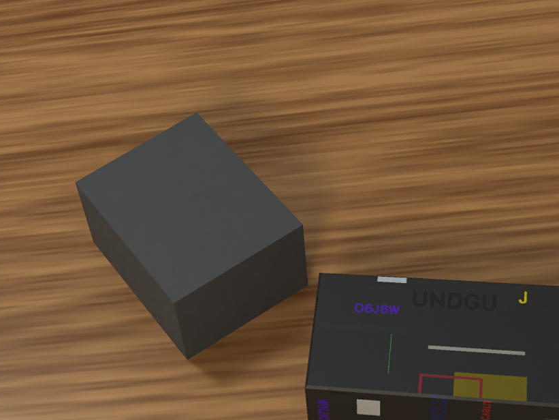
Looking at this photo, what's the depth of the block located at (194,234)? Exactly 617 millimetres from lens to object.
Depth: 617 millimetres.

